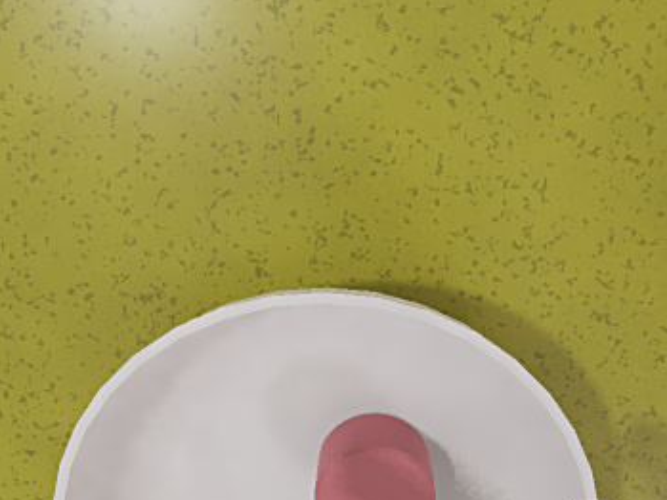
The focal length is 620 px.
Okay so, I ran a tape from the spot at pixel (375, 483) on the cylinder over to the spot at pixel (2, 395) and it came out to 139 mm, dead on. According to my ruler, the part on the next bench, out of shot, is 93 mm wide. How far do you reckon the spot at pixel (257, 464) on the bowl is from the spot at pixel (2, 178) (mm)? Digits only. 133
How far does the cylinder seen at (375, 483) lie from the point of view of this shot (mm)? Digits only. 206
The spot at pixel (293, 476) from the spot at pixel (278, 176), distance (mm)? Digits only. 111
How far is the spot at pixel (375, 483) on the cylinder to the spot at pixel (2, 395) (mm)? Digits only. 139
